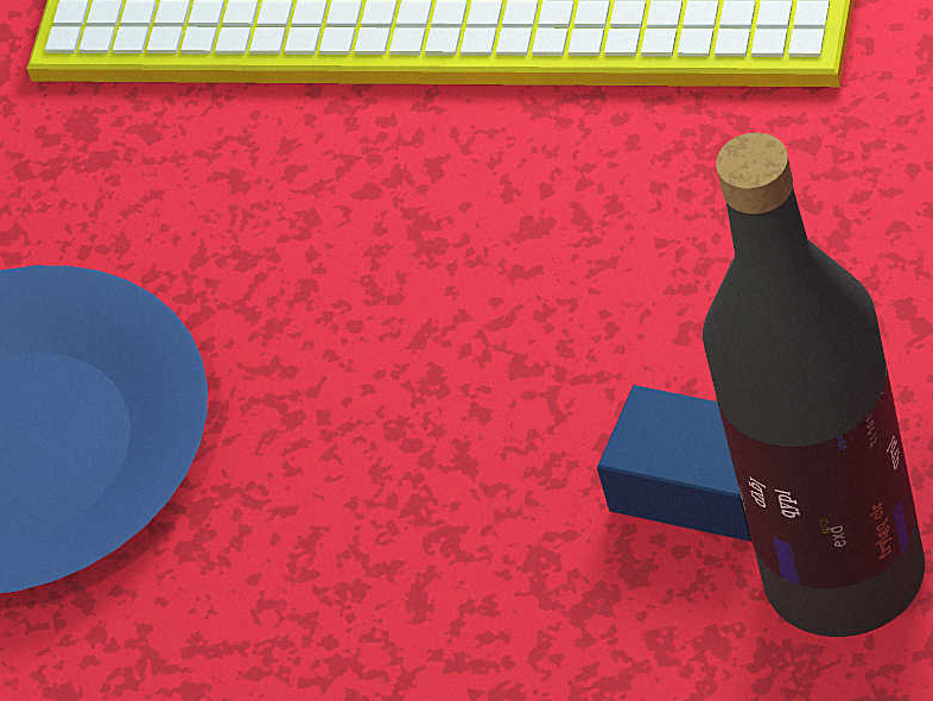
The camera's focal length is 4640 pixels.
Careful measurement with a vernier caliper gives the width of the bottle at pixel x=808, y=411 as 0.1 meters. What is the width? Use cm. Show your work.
Physical span = 10.0 cm (your figure)
Answer: 10.0 cm
